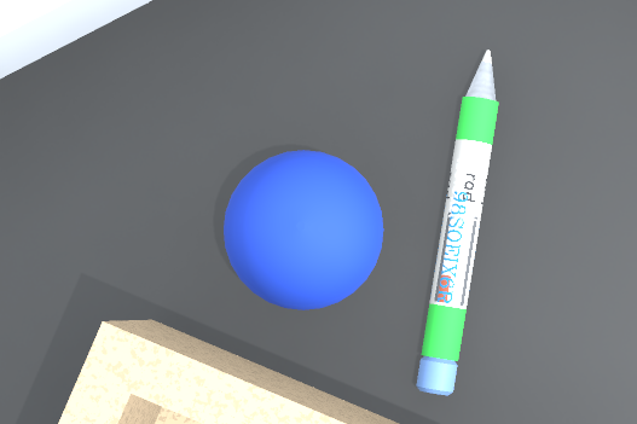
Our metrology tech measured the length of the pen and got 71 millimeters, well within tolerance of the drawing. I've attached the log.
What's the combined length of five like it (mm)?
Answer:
355
